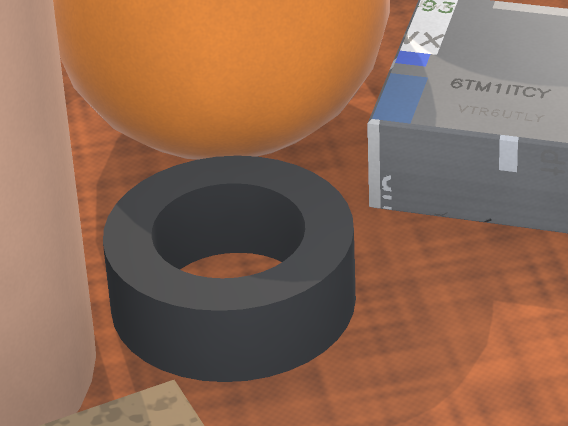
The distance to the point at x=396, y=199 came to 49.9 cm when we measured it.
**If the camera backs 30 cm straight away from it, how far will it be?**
79.9 cm

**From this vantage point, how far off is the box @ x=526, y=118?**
Approx. 48.6 cm

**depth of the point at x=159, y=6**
Approx. 47.2 cm

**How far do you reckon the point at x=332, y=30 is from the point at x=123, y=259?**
Approx. 7.2 cm

